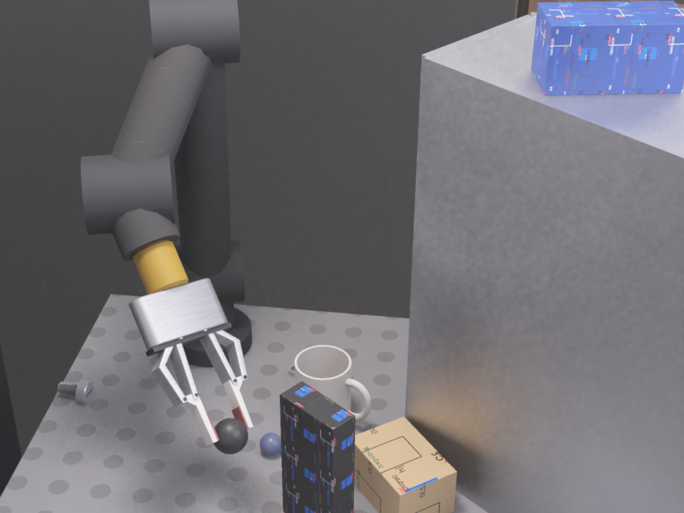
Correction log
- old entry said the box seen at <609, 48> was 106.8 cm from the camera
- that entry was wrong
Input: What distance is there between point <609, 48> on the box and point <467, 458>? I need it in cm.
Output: 54.9
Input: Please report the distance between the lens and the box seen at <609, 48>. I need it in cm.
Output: 109.7
